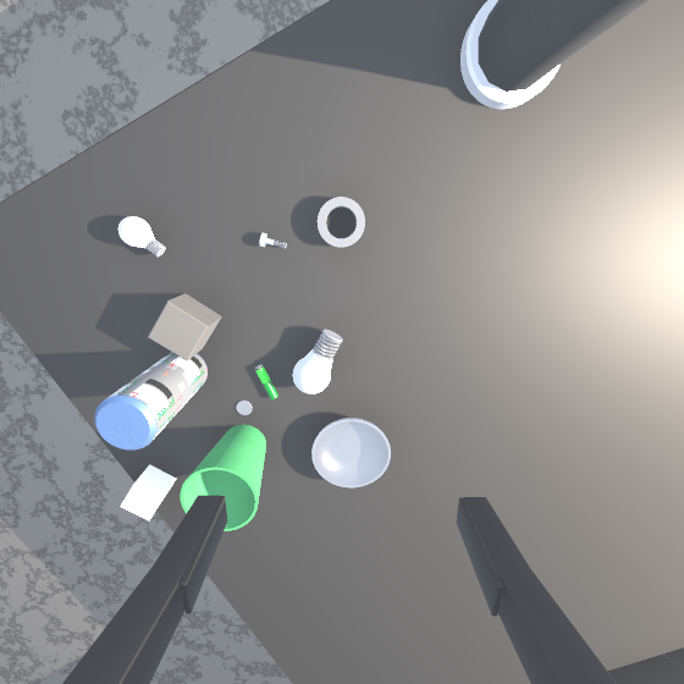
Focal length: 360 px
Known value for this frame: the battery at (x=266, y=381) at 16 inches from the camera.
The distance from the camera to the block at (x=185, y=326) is 13.9 inches.
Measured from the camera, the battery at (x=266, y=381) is 16 inches away.
